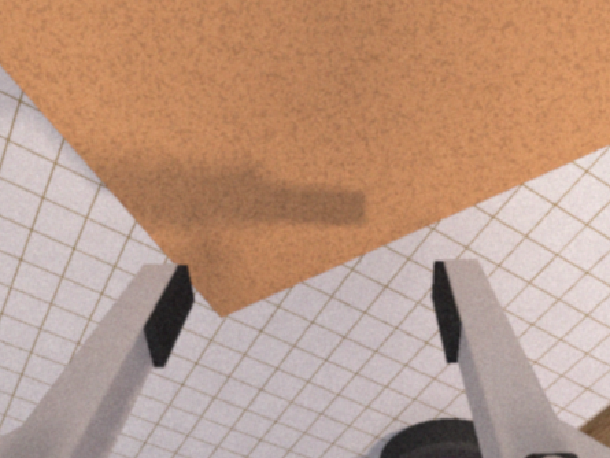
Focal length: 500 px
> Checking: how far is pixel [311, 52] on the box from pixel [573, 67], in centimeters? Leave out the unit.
6.2
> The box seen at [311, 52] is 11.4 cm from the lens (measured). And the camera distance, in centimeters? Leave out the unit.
11.4
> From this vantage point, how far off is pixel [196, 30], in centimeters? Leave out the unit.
11.4
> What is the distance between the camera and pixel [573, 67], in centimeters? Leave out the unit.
11
